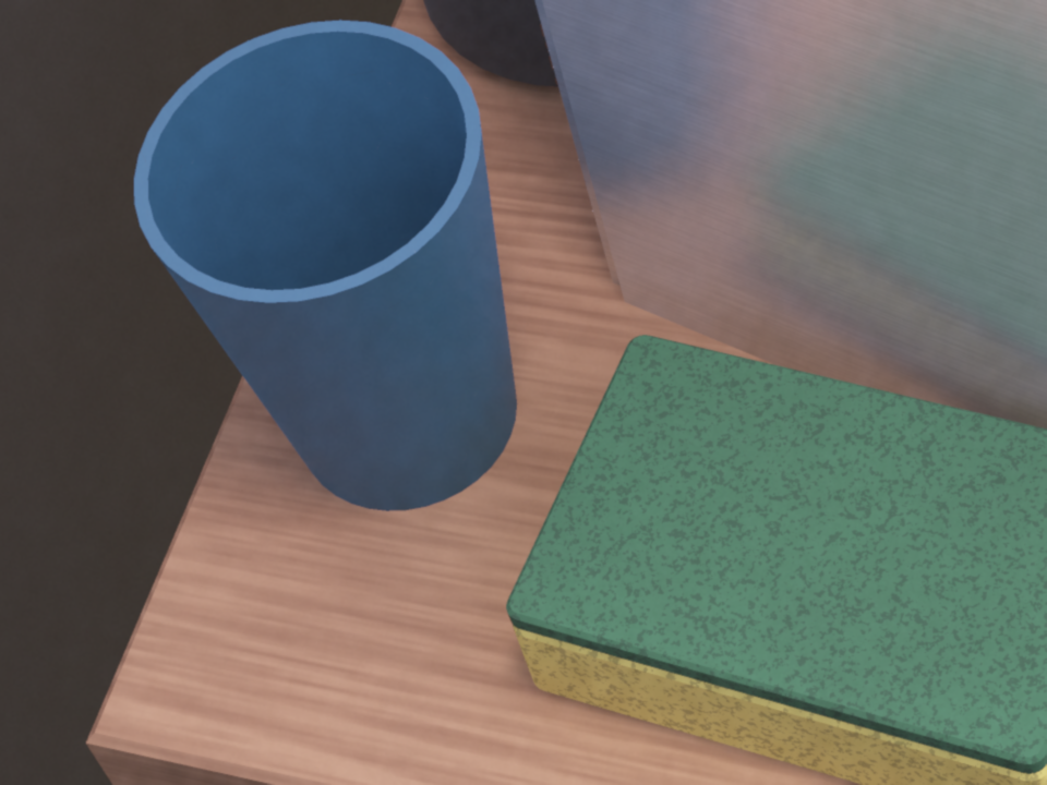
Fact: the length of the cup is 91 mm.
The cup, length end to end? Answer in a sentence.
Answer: The true length of the cup, not its pixel size, is 91 mm.
